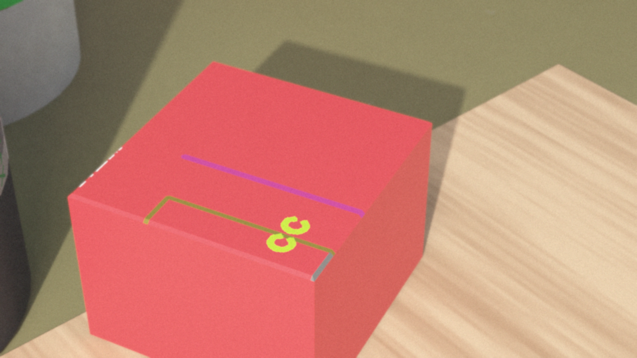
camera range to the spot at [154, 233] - 0.274 m
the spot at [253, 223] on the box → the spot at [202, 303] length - 0.024 m
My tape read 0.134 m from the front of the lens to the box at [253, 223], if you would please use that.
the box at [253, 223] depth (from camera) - 0.134 m
